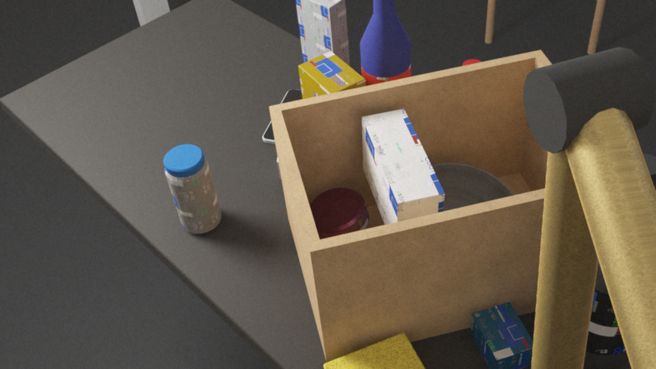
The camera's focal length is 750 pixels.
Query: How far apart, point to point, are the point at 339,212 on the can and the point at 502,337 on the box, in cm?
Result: 27.5
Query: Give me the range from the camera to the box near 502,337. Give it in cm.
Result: 92.2
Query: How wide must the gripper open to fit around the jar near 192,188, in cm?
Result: 6
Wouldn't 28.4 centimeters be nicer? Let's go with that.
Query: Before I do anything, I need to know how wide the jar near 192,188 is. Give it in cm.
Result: 6
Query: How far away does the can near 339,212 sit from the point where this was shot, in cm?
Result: 104
